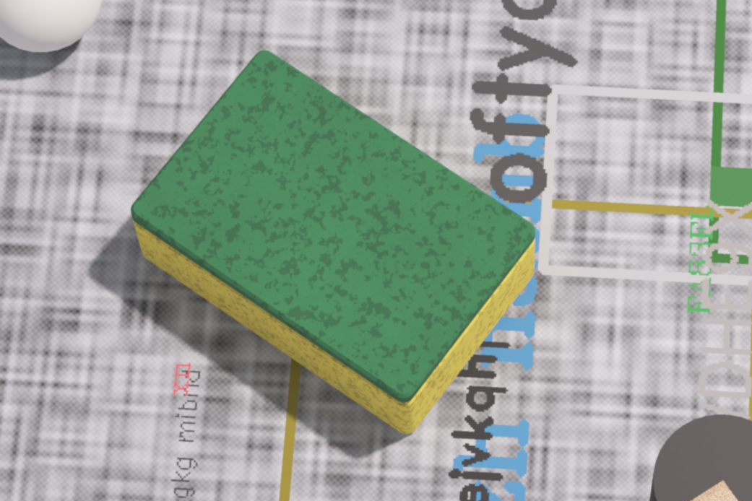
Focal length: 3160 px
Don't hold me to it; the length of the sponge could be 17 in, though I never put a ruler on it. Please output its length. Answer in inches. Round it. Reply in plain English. The span of the sponge along its longest direction is 4 in.
